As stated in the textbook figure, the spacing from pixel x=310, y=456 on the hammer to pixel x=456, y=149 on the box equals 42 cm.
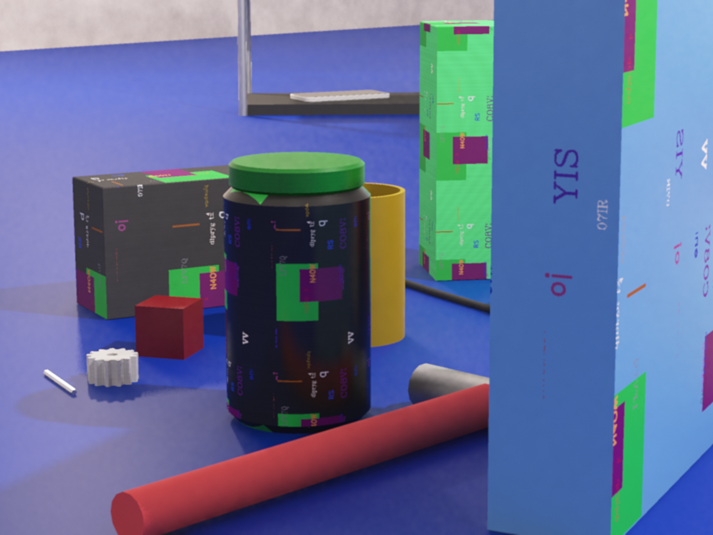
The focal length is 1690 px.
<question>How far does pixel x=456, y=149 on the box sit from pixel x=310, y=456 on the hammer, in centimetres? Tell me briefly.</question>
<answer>The stated value is 42 cm.</answer>
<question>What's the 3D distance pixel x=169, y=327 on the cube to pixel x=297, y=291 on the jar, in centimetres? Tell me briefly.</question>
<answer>It comes to 16 cm.</answer>
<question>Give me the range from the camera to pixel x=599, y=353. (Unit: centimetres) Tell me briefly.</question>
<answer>Depth: 59 cm.</answer>
